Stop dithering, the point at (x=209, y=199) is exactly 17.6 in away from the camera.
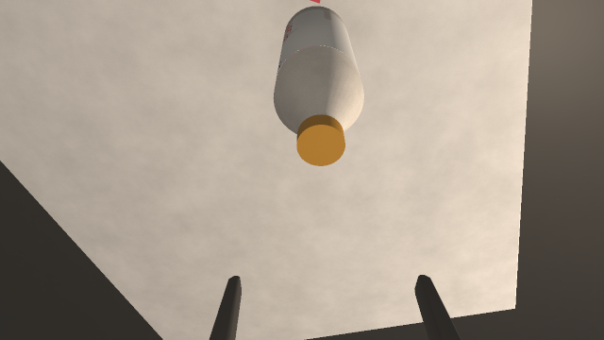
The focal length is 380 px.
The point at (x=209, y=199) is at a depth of 17.6 in.
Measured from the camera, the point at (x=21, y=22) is 13.1 in away.
